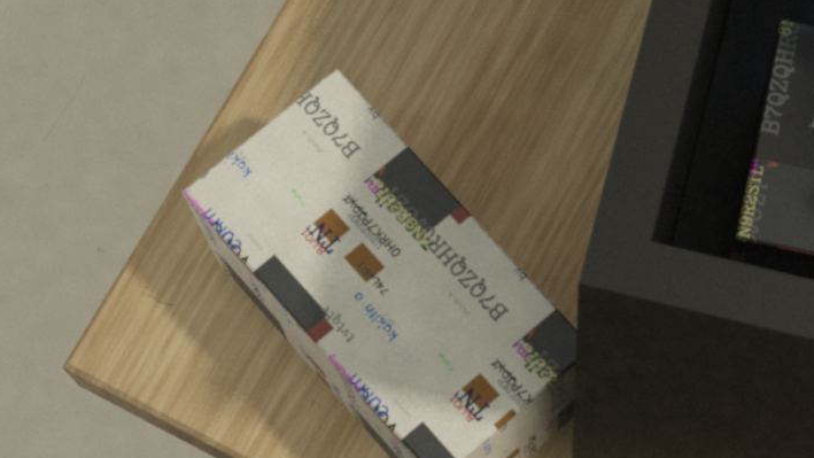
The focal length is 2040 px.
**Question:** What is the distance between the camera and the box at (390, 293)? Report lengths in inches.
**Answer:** 24.4 inches.

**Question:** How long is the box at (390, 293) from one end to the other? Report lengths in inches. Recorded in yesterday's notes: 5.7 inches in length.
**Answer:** 5.7 inches.

